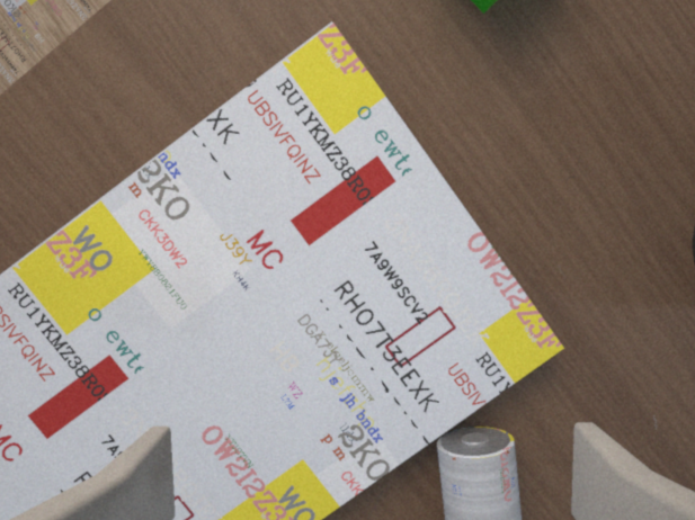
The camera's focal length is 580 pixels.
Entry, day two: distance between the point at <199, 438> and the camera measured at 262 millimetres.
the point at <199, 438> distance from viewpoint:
262 millimetres
